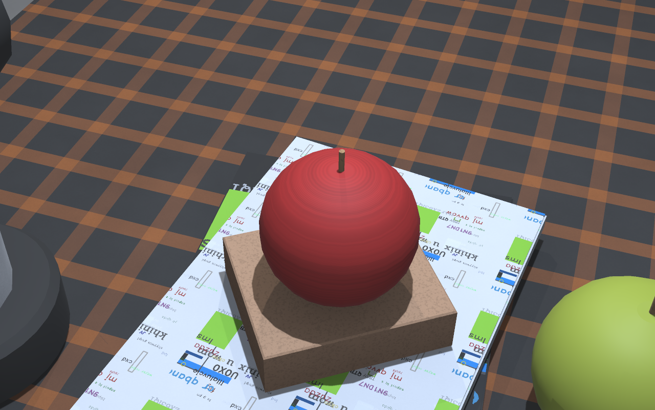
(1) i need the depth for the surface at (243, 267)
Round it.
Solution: 43 cm
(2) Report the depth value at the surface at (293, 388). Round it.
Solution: 40 cm
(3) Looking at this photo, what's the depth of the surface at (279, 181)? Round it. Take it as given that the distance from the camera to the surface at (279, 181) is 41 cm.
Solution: 41 cm
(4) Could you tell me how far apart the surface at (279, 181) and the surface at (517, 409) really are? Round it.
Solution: 17 cm
